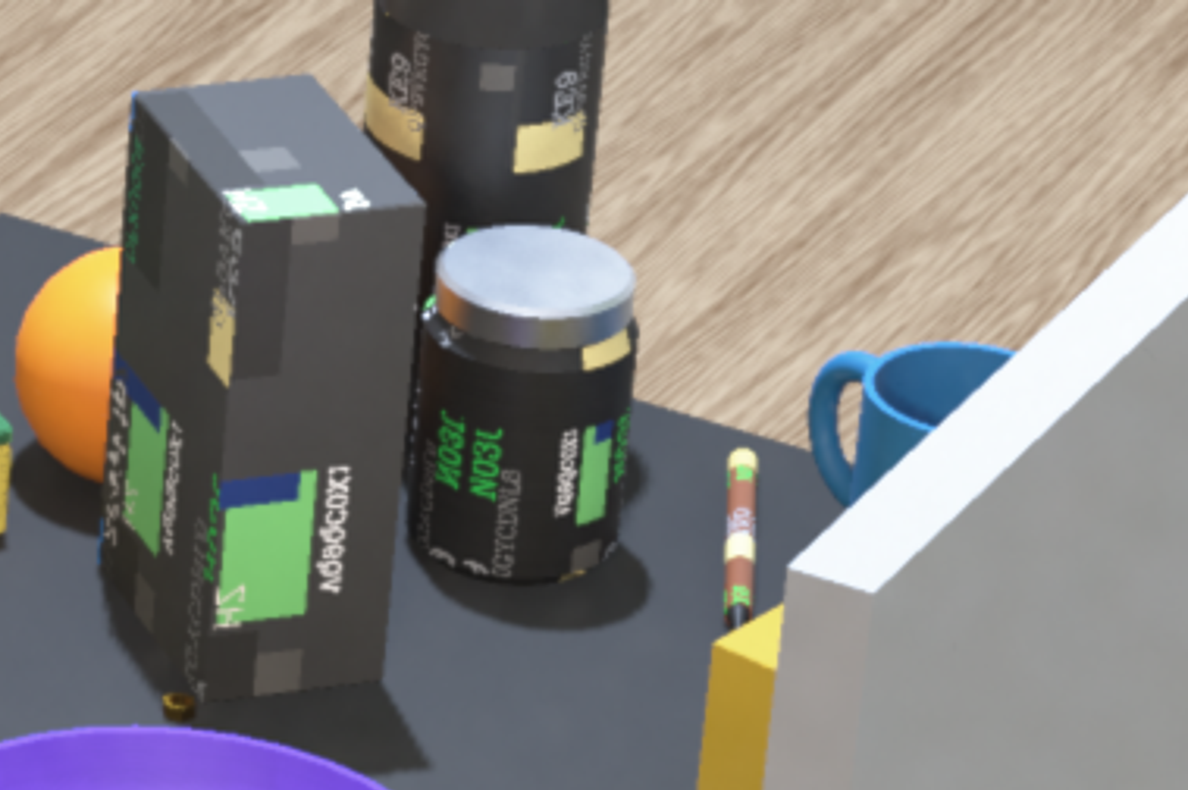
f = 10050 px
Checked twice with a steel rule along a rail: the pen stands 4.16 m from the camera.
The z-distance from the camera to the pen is 4.16 m.
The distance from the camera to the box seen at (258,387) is 3.97 m.
